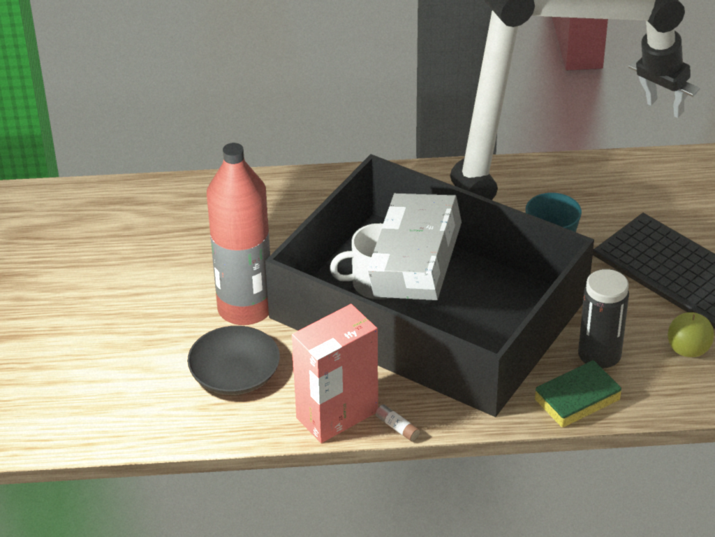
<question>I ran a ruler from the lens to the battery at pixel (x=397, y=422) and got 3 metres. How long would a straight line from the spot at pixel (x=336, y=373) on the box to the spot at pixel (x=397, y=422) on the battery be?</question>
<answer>Straight line: 0.16 metres.</answer>
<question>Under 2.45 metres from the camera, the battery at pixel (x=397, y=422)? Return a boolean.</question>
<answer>false</answer>
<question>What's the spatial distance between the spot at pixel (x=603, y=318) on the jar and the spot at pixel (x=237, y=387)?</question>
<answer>It comes to 0.65 metres.</answer>
